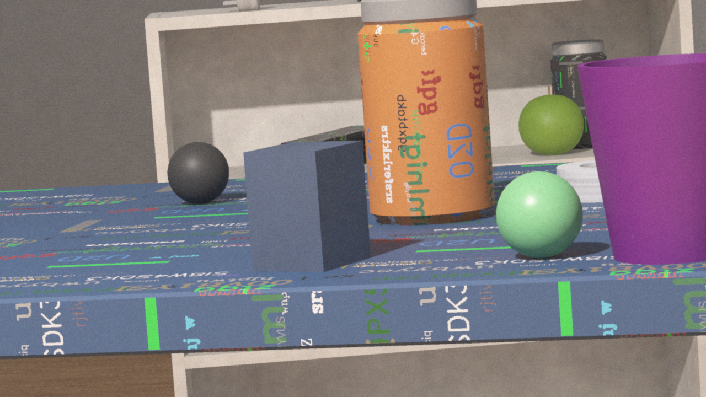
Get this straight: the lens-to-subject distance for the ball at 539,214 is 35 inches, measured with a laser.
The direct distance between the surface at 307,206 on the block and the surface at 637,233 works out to 5 inches.
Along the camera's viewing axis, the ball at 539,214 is 35 inches out.
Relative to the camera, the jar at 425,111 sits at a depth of 40 inches.
